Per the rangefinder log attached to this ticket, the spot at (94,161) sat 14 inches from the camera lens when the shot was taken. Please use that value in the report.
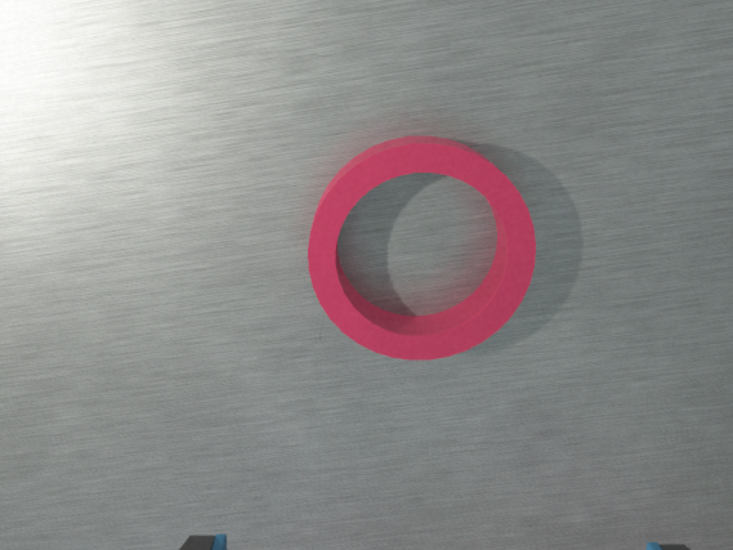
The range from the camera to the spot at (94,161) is 14 inches.
